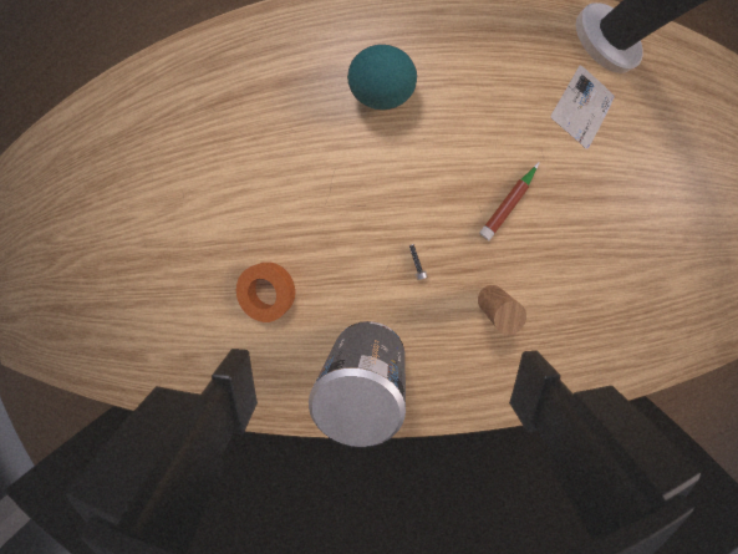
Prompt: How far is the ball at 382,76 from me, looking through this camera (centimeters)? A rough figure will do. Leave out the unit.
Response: 22

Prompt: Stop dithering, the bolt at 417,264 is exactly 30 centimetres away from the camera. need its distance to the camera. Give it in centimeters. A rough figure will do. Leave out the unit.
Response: 30

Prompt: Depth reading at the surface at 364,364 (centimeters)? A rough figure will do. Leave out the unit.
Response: 23

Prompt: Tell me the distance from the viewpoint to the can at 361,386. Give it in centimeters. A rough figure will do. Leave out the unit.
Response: 22

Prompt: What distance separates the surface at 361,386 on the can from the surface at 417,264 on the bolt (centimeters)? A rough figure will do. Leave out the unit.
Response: 13

